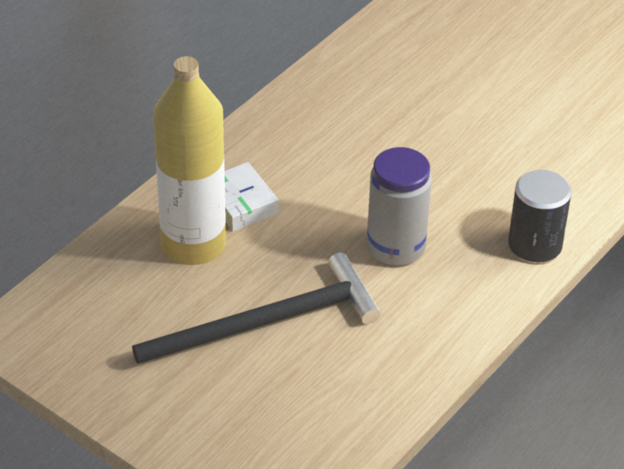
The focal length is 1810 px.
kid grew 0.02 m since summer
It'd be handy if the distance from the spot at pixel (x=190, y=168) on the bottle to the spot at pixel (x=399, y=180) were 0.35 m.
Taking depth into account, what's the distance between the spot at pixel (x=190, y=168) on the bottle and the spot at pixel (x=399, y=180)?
0.27 m
